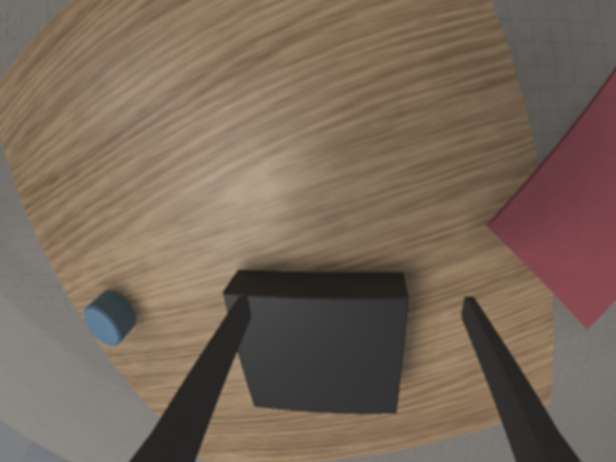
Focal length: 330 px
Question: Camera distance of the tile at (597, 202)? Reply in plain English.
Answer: Its depth is about 114mm.

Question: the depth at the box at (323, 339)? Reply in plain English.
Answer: 140mm or so.

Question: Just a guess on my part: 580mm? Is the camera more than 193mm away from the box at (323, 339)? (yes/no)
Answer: No.

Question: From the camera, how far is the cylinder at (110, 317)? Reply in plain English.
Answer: It's roughly 164mm from the lens.

